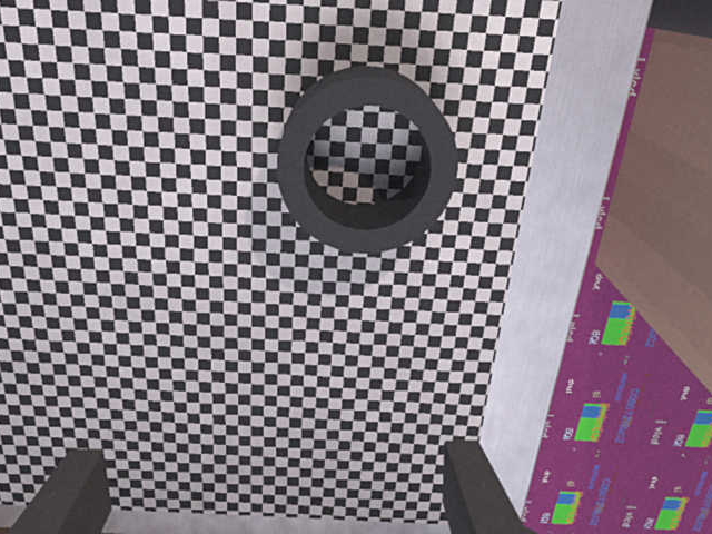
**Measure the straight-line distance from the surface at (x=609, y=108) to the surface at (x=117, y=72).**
about 315 millimeters

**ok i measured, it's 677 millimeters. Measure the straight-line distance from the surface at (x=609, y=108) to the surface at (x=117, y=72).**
677 millimeters

